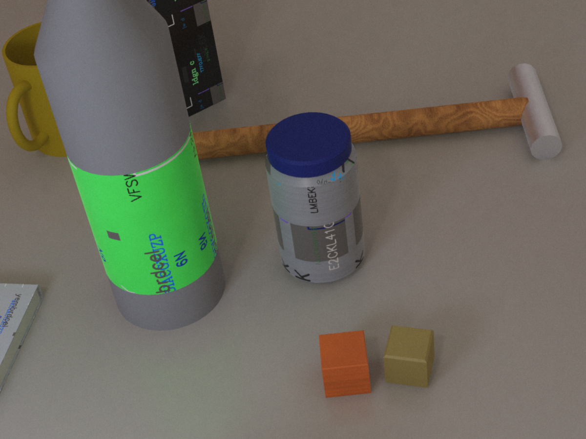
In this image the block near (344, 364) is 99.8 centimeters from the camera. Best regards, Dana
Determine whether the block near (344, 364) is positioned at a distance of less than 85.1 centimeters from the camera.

no

